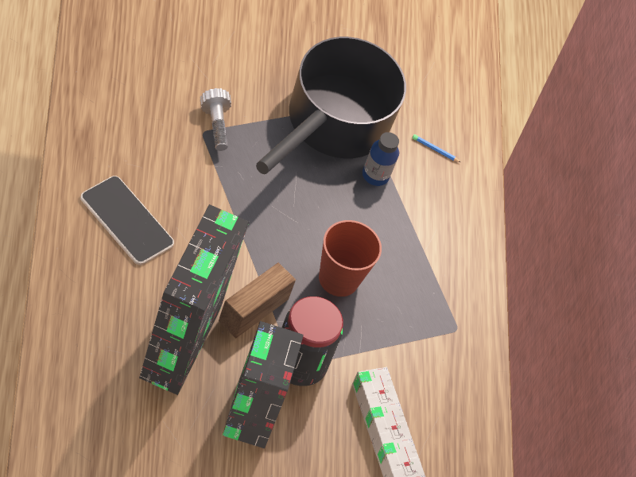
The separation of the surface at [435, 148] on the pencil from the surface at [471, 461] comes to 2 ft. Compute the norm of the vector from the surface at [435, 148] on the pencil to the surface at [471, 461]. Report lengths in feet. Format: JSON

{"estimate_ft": 2}

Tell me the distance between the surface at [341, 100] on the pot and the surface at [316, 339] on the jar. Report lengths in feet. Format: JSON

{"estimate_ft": 2}

